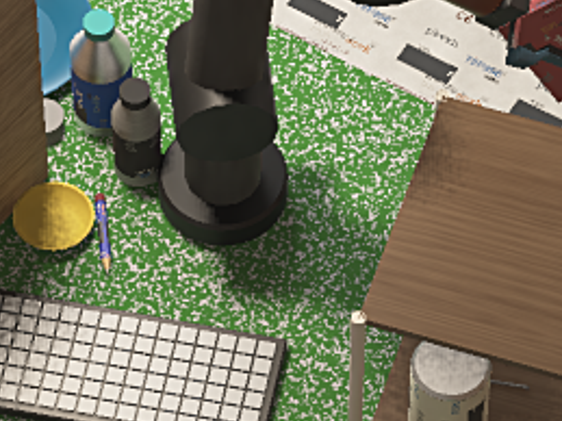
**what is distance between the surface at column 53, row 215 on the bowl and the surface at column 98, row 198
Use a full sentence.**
Measured point to point, the surface at column 53, row 215 on the bowl and the surface at column 98, row 198 are 0.05 m apart.

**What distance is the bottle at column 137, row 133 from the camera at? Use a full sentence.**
The camera depth at the bottle at column 137, row 133 is 4.33 m.

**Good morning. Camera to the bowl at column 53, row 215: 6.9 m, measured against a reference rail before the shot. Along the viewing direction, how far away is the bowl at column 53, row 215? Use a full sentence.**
The camera sees the bowl at column 53, row 215 at a depth of 6.9 m.

